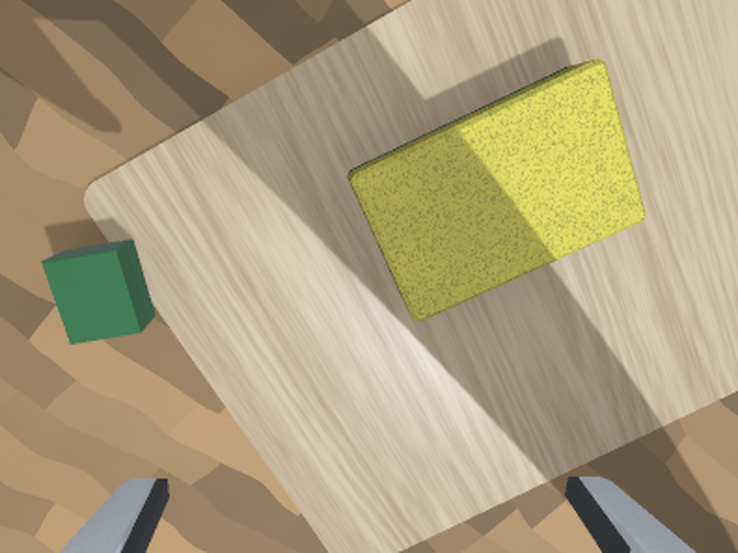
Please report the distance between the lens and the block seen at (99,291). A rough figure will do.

It's roughly 0.2 metres from the lens.

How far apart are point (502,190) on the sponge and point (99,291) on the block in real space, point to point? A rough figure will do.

I'd say 0.17 metres.

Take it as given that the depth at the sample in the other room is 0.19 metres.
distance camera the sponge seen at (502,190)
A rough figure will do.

I'd say 0.2 metres.

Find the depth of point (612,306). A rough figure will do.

The depth is 0.25 metres.

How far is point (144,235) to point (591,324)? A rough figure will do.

About 0.22 metres apart.

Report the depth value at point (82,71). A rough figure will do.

About 0.2 metres.

